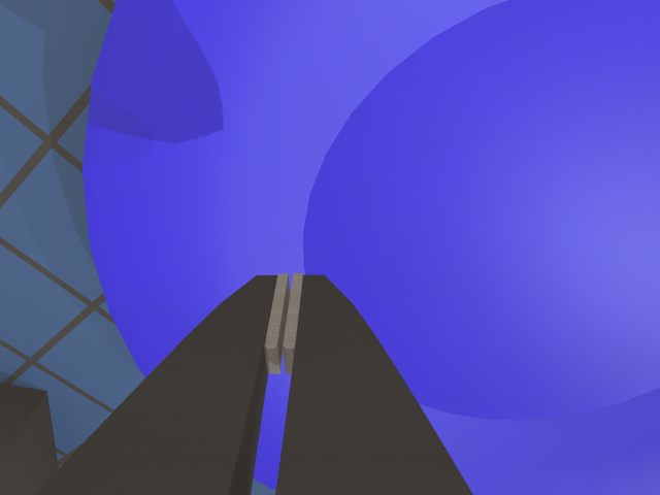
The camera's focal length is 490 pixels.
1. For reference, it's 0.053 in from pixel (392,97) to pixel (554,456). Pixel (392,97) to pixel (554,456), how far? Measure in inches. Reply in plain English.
0.053 in can't be right. It looks like about 6.1 in.
